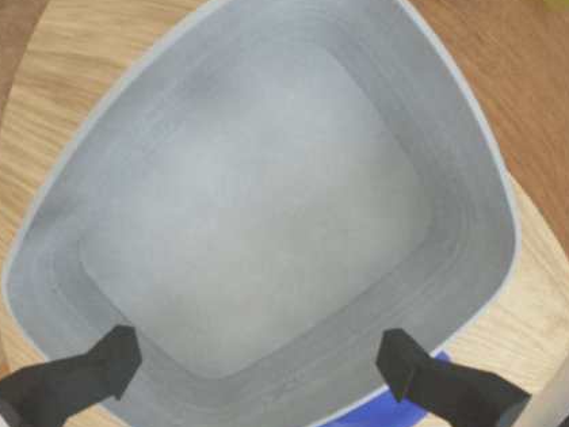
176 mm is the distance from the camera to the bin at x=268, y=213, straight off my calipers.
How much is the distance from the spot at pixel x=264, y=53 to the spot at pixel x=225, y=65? around 39 mm
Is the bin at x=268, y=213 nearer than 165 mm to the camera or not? no
